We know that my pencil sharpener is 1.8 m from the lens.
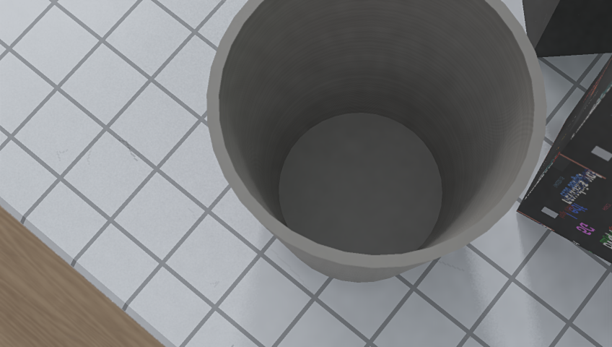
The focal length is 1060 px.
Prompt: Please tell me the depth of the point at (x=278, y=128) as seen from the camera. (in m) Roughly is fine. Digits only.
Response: 0.32

